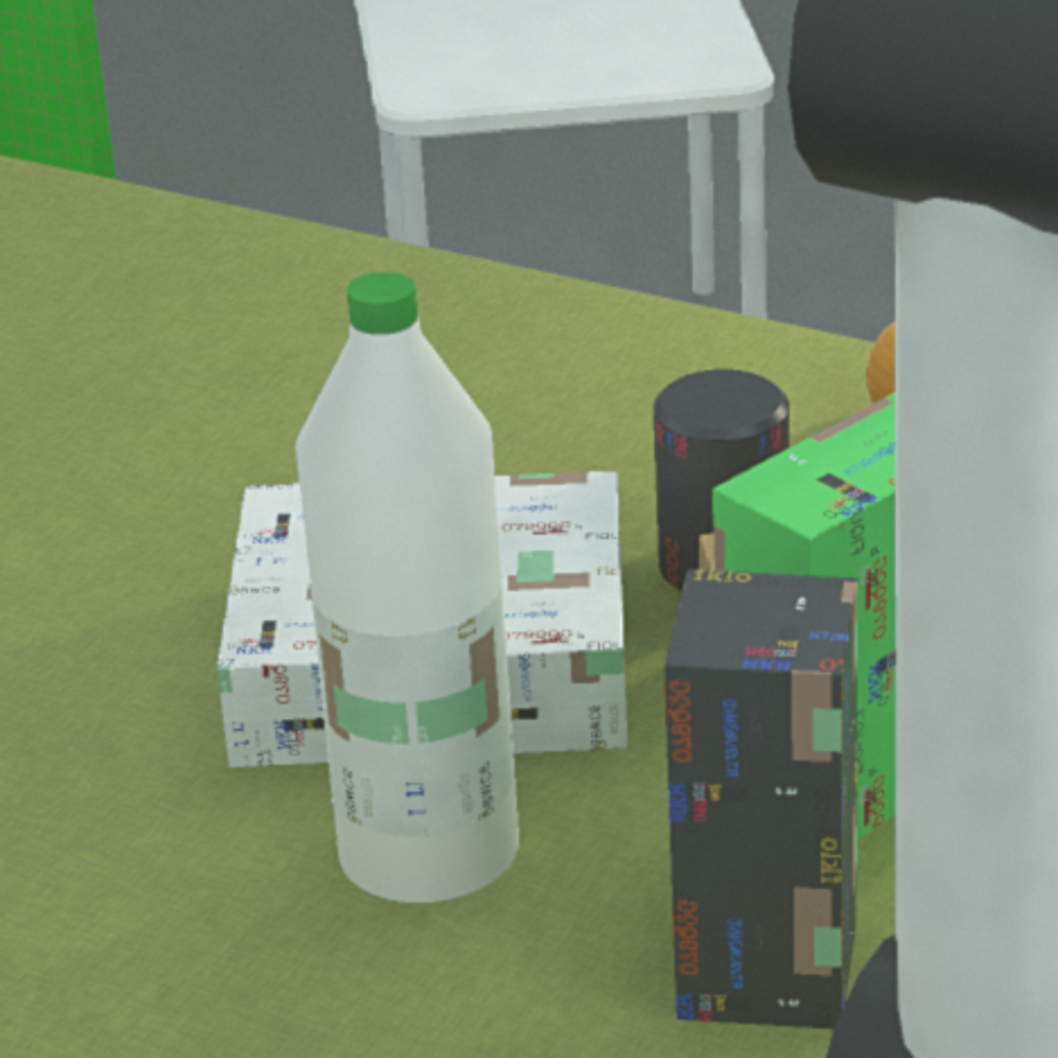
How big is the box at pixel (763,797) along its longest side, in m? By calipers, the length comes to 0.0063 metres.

It looks closer to 0.21 metres, so I'd double-check that 0.0063 metres.

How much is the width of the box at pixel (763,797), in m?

0.08 metres

